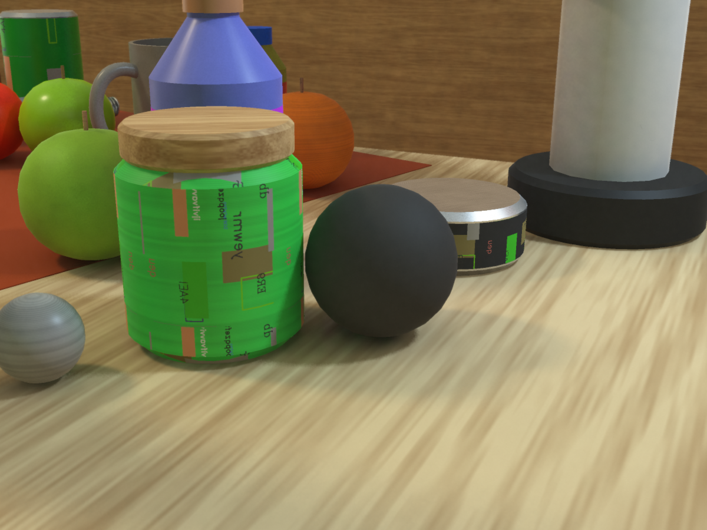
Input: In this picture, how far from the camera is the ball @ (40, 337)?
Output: approx. 0.324 meters
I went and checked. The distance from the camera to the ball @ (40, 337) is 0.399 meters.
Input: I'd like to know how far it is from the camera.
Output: 0.399 meters
